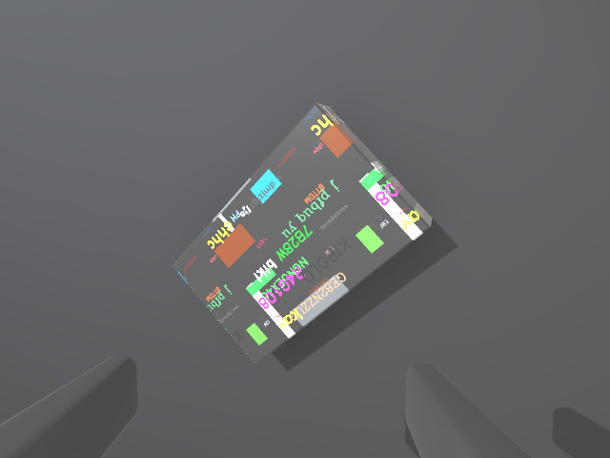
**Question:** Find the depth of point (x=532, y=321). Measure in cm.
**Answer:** 17.2 centimeters

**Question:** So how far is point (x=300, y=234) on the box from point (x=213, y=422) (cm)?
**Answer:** 16.7 centimeters

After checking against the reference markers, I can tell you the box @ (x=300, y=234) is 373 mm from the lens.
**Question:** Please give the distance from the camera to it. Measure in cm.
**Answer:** 37.3 centimeters

